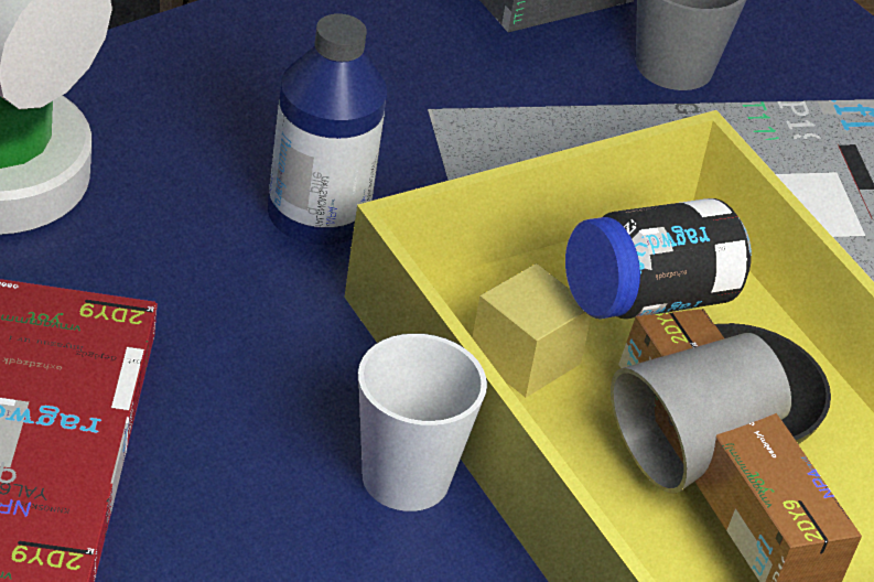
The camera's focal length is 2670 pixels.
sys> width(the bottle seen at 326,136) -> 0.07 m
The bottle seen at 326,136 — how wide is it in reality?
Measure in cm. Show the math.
True span ≈ 7.0 cm (given)
No estimate is needed, so the answer is 7.0 cm.
